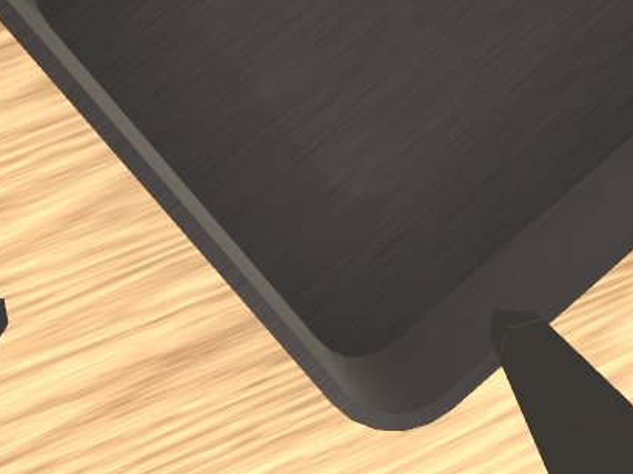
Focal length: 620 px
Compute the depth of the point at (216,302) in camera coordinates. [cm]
Seen from the camera, the point at (216,302) lies at a depth of 16.6 cm.
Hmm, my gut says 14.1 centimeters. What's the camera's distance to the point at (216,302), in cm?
The camera sees the point at (216,302) at a depth of 16.6 cm.
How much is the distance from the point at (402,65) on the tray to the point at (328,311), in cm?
The distance from the point at (402,65) on the tray to the point at (328,311) is 6.9 cm.
